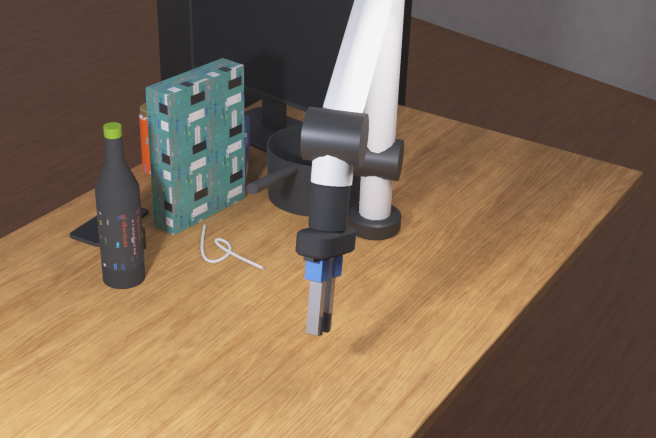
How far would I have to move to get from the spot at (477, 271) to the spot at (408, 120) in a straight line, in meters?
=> 0.68 metres
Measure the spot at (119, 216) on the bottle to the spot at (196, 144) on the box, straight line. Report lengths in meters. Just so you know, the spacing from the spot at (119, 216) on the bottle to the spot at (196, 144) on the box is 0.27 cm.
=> About 0.27 metres, going by the photo. Is 0.27 cm a typo?
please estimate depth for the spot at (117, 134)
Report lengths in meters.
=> 1.75 metres
